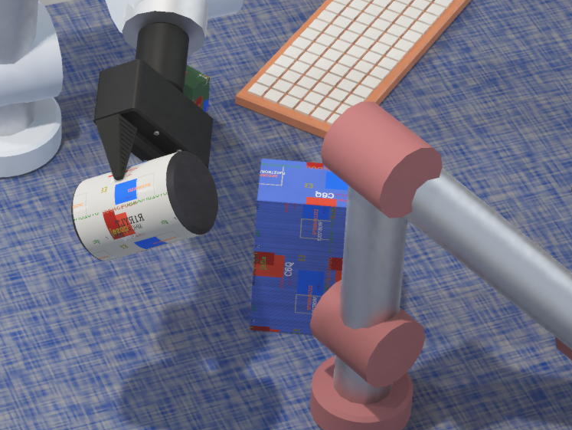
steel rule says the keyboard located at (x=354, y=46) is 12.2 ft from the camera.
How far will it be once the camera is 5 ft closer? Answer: 7.2 ft
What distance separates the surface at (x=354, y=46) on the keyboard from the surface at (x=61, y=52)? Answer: 1.2 ft
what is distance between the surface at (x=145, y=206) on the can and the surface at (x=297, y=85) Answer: 2.4 ft
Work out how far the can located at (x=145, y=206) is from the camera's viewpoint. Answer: 9.7 ft
